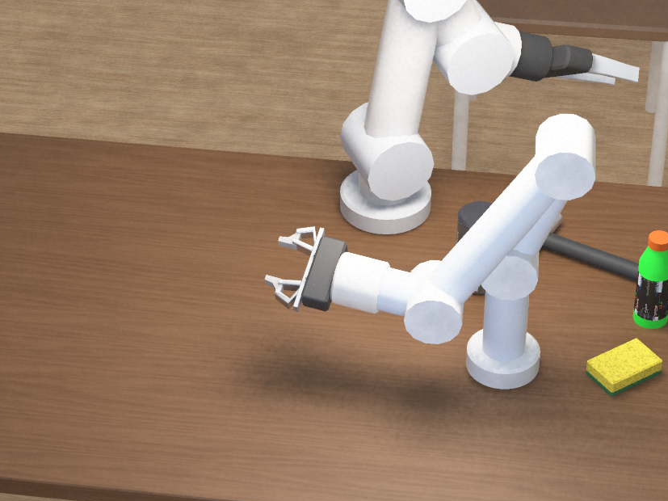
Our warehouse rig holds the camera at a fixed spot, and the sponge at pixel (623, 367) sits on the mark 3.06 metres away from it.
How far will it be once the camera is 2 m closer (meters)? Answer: 1.06 m.
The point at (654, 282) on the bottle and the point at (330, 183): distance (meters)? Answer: Around 0.55 m.
